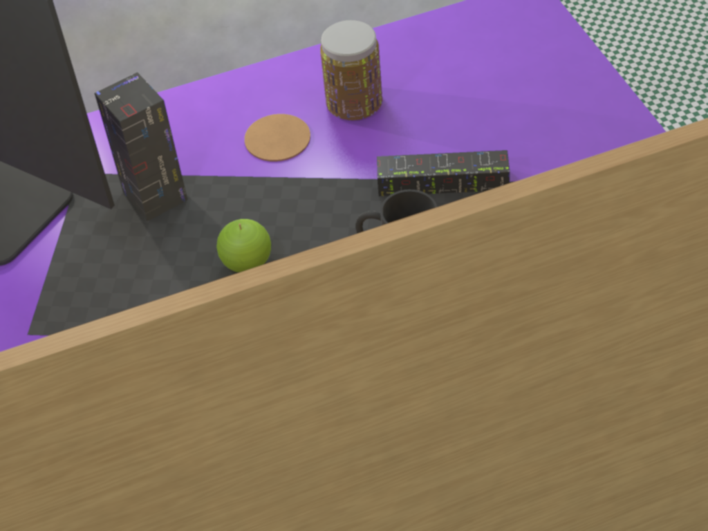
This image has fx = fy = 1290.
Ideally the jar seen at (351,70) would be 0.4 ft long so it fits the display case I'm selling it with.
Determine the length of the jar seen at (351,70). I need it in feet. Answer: 0.5 ft
